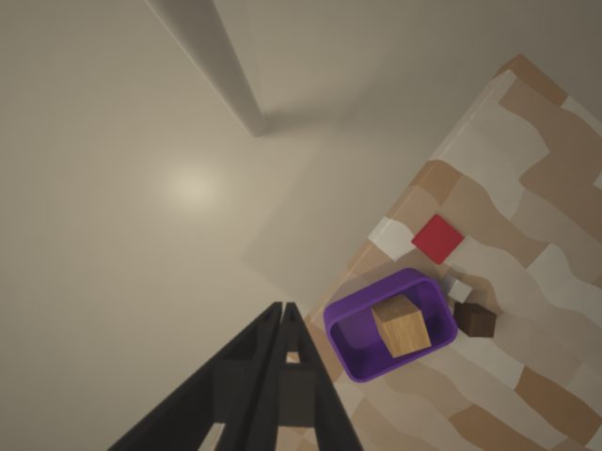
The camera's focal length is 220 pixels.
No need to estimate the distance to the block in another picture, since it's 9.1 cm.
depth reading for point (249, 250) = 95.9 cm
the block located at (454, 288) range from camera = 27.8 cm
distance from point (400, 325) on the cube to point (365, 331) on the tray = 6.5 cm
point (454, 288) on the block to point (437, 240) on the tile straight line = 6.5 cm
